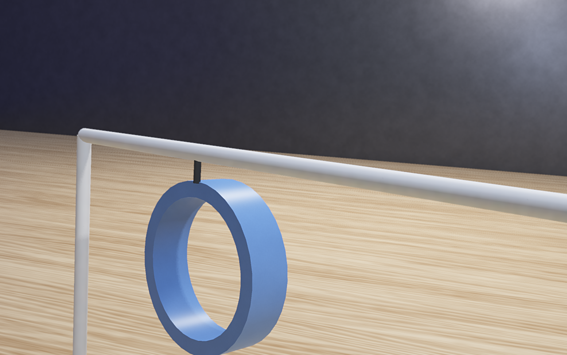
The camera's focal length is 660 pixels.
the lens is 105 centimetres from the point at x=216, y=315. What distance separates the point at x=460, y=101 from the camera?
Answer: about 402.6 centimetres
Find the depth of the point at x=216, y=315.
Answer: 105 centimetres
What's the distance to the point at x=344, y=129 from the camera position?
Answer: about 428.2 centimetres
